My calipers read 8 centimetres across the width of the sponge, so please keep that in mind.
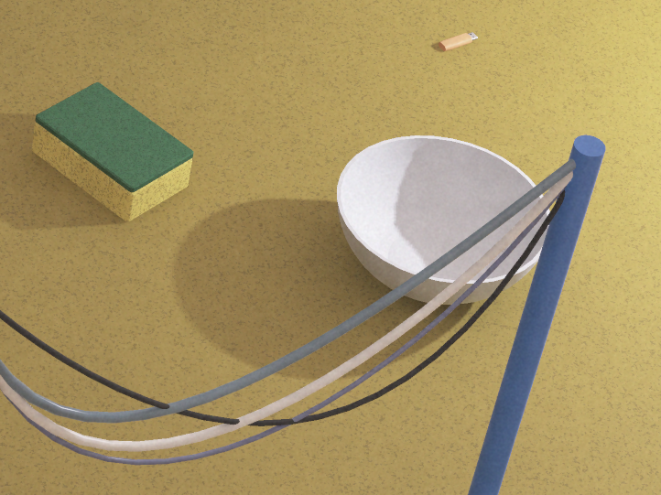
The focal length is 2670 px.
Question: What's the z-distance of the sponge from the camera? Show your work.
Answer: Actual span = 8.0 cm (as stated)
Edges: (82, 189), (140, 113)
Span in the image = √((140 - 82)² + (189 - 113)²) = 96 px
Depth = focal length × actual span / span in the image = 2670 × 8.0 / 96 = 222.5 cm
